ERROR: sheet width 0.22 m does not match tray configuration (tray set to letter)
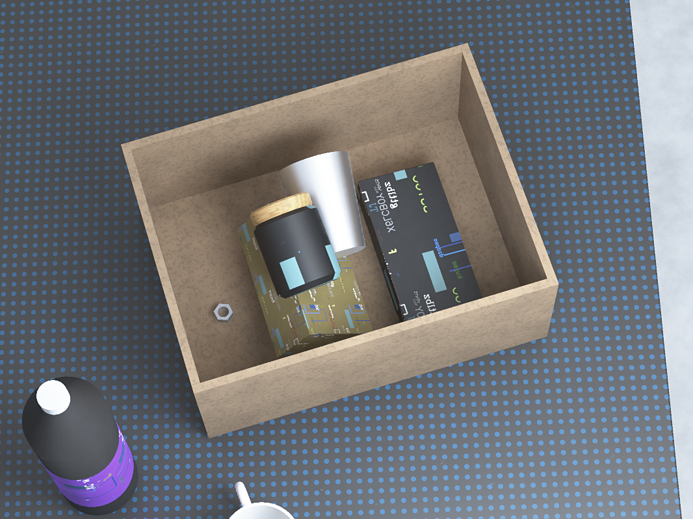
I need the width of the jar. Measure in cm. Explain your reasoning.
Depth ≈ 202.5 cm
Edges: (262, 257), (326, 232)
Size in pixels = sqrt((326 - 262)^2 + (257 - 232)^2) = 69 px
Focal length ≈ 1900 px
Physical size = depth * size in pixels / focal length = 202.5 * 69 / 1900 = 7.4 cm
